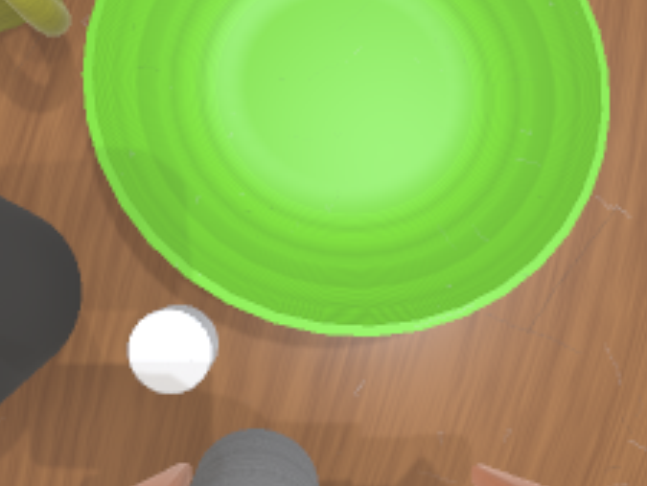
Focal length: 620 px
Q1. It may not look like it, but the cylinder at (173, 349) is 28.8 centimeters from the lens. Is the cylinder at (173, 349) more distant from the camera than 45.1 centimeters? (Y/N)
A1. N

